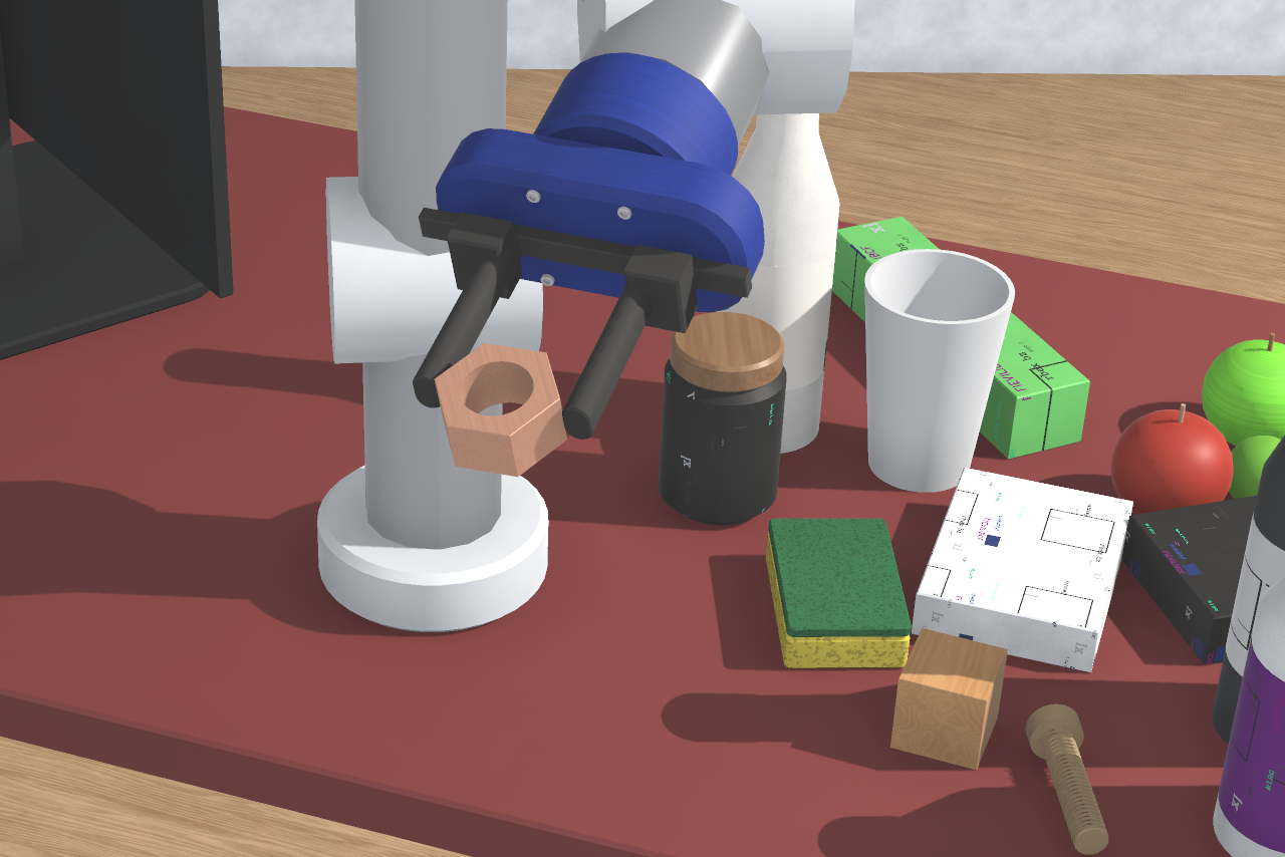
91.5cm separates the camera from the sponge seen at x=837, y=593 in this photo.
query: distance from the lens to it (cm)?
91.5cm.
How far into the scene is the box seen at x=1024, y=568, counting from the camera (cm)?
93.3cm.
